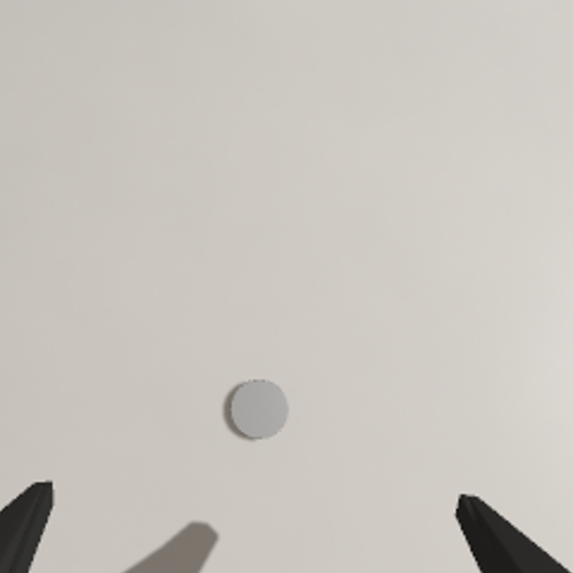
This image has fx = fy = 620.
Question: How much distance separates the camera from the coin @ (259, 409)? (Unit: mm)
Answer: 192 mm from the camera.

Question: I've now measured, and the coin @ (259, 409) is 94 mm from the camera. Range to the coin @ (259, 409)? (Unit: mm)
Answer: Depth: 94 mm.

